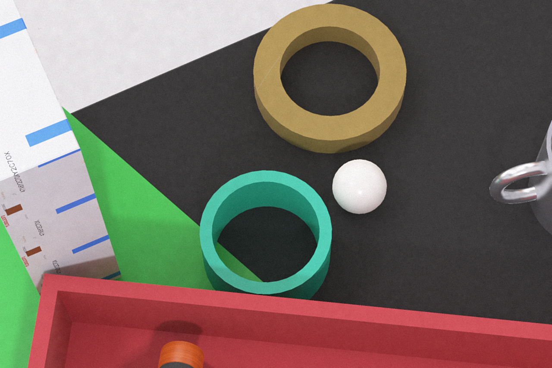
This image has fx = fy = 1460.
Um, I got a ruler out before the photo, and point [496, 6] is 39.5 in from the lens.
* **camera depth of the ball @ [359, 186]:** 36.1 in
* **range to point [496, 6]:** 39.5 in
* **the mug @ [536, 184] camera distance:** 36.3 in
